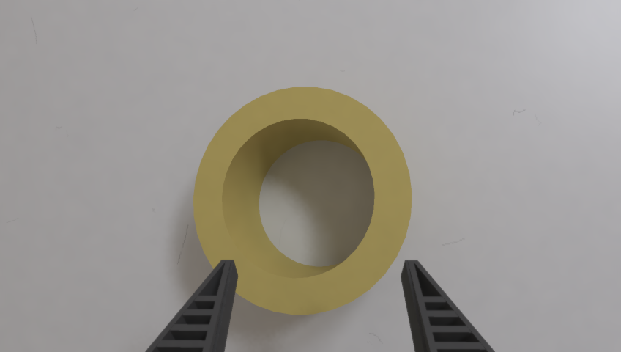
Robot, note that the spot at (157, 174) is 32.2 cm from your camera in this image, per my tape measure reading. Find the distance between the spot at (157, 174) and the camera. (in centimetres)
32.2 cm.

